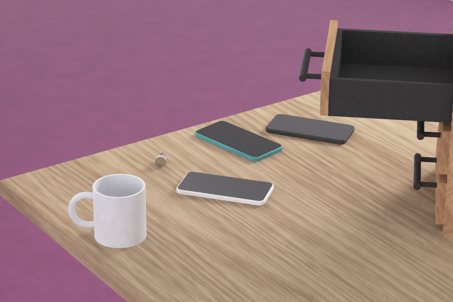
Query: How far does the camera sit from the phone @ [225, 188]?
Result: About 7.7 feet
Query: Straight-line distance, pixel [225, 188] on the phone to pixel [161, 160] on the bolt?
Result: About 0.5 feet
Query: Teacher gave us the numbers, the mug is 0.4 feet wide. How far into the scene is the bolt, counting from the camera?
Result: About 8.5 feet
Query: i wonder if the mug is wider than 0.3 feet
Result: Yes
